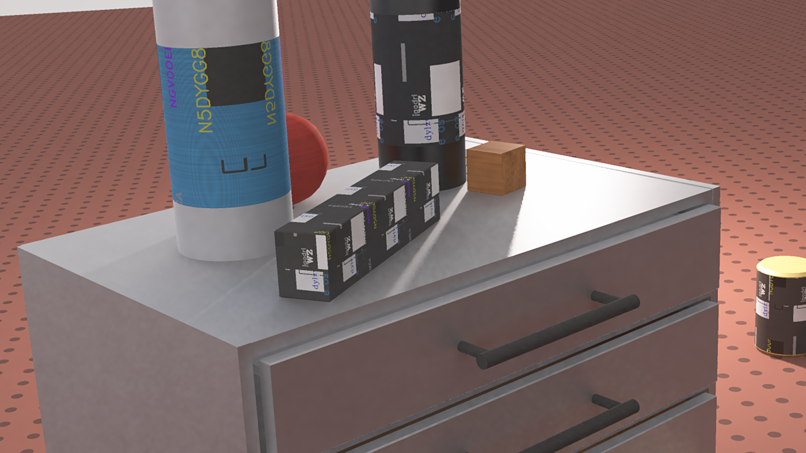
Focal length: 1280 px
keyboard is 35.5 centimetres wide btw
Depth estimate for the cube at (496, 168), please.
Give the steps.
Actual size ≈ 5.0 cm
Opposite edges: (466, 169), (525, 167)
Apparent size = √((525 − 466)² + (169 − 167)²) = 59 px
Distance from the camera = focal length × actual size ÷ apparent size = 1280 × 5.0 ÷ 59 = 108.5 cm
